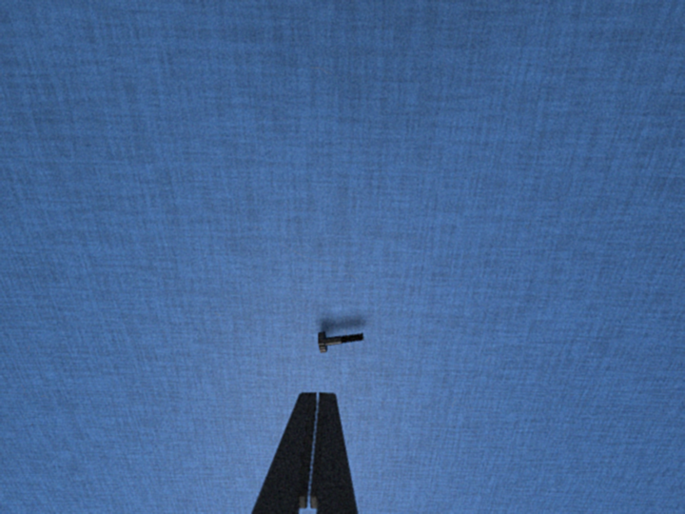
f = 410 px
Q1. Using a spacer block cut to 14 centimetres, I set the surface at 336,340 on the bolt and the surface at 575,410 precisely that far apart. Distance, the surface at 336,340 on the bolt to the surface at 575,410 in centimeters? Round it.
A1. 14

